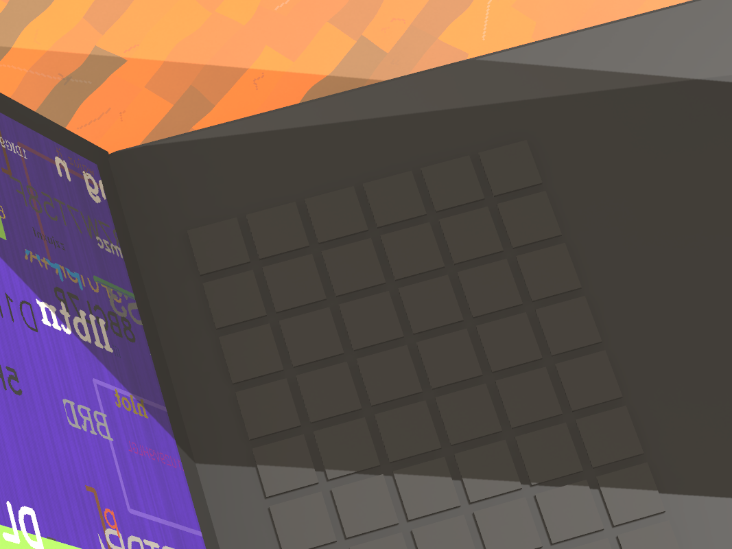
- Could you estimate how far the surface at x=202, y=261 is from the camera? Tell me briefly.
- Measured from the camera, the surface at x=202, y=261 is 0.745 m away.
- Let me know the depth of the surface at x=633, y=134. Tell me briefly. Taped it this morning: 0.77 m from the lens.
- Seen from the camera, the surface at x=633, y=134 lies at a depth of 0.77 m.
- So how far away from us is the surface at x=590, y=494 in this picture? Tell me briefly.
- The z-distance from the camera to the surface at x=590, y=494 is 0.716 m.
